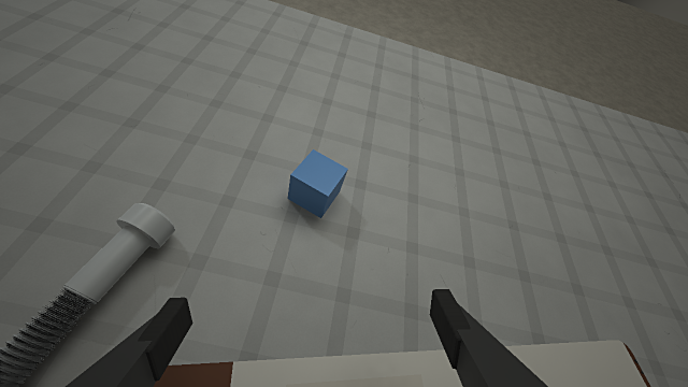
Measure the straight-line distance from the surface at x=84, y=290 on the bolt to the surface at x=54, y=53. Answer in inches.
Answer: 8.5 inches
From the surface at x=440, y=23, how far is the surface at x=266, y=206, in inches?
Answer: 89.1 inches
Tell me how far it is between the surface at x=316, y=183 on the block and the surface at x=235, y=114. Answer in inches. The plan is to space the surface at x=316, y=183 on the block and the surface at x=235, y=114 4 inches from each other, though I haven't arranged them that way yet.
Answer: 4.2 inches
